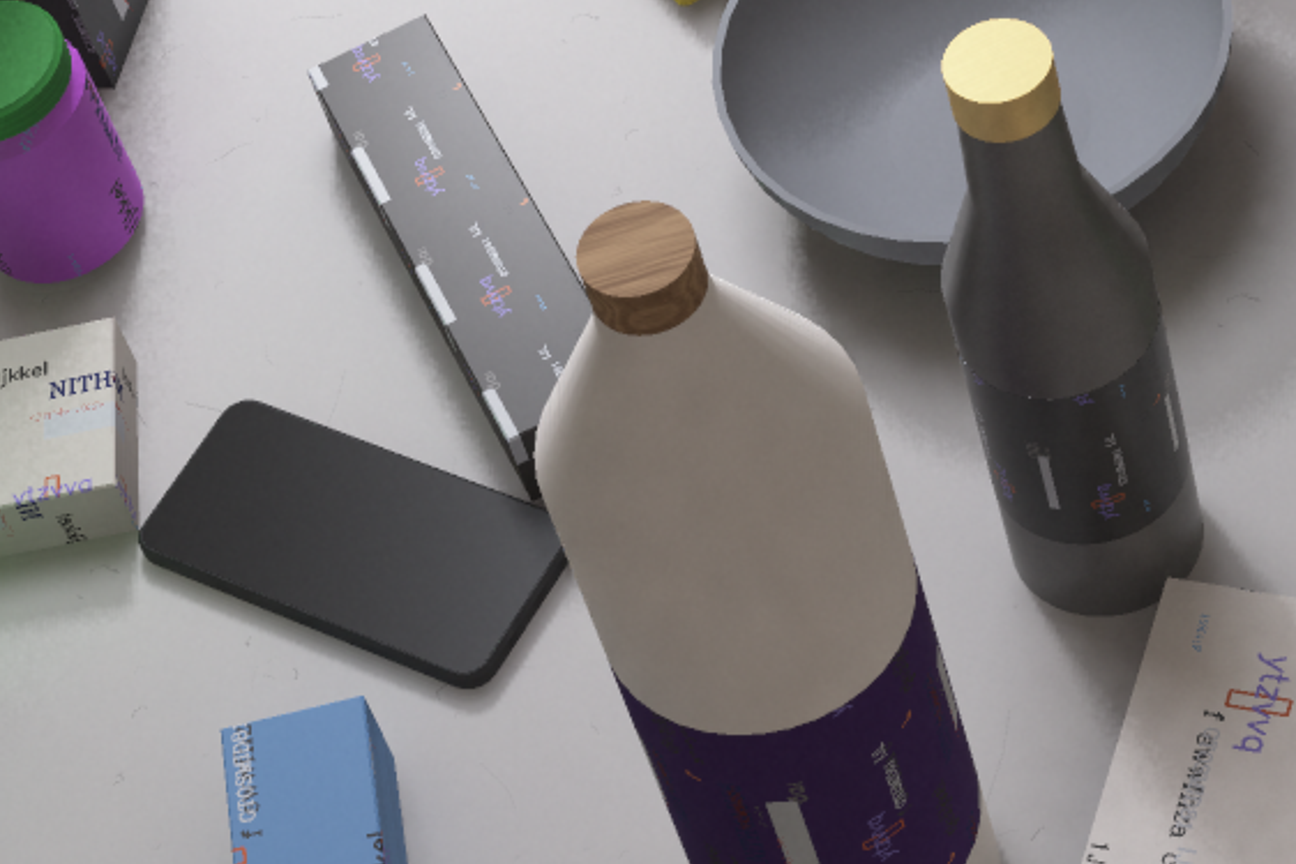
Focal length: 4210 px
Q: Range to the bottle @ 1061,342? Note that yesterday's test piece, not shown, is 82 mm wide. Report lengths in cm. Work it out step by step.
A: Physical span ≈ 5.9 cm
Opposite edges: (955, 342), (1156, 292)
Span in the image = sqrt((1156 - 955)^2 + (342 - 292)^2) = 207 px
Distance from the camera = focal length * physical span / span in the image = 4210 * 5.9 / 207 = 120.0 cm
